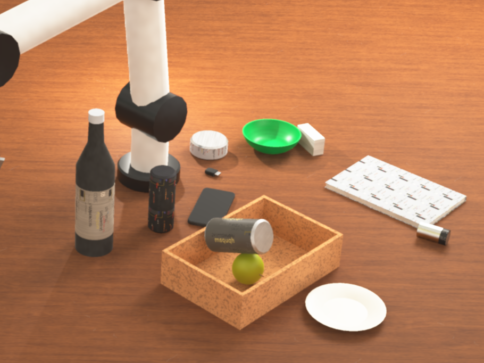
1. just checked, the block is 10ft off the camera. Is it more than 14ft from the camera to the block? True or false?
False.
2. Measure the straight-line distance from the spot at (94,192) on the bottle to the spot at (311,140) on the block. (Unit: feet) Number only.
2
